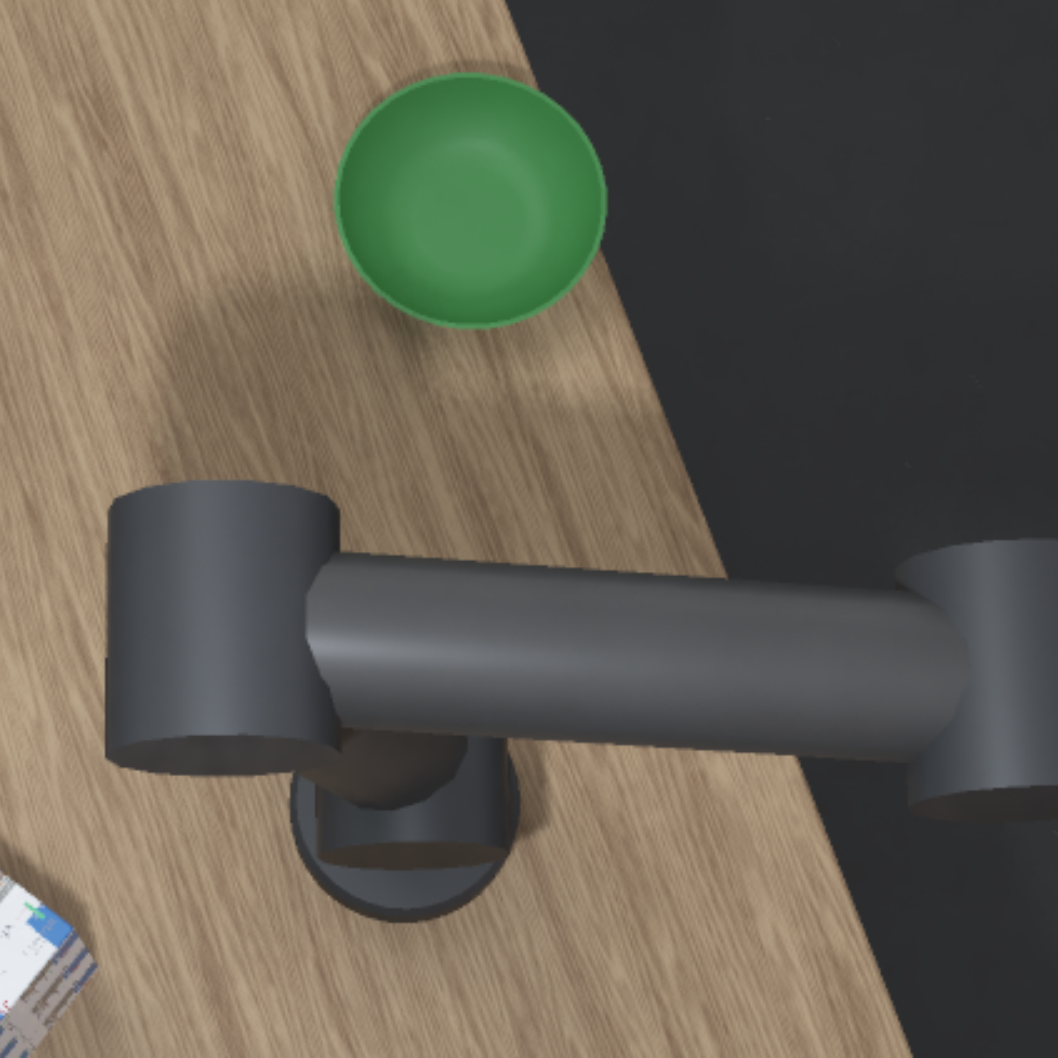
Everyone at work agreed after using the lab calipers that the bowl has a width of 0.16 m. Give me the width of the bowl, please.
0.16 m
